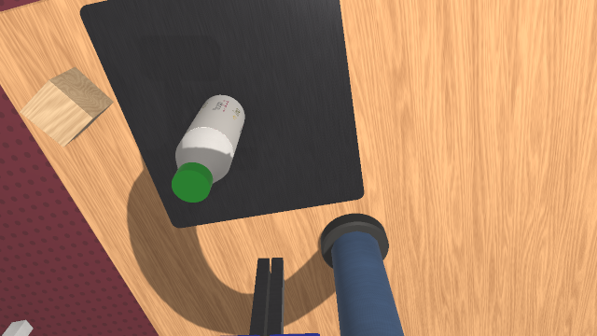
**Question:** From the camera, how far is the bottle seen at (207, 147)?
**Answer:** around 32.1 cm

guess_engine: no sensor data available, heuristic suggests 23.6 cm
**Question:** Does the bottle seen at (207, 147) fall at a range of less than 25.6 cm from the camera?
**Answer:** nope

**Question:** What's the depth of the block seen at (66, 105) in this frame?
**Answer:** around 37.5 cm

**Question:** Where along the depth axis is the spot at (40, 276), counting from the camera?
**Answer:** around 142.2 cm

